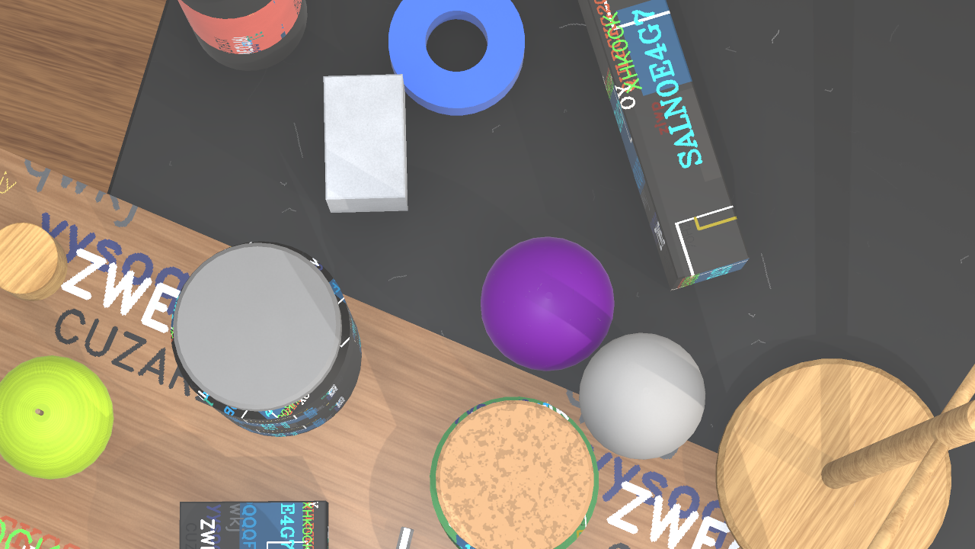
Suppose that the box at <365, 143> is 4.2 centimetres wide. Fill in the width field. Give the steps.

Actual span = 4.2 cm (your figure)
There's nothing to calculate: the width is 4.2 cm.
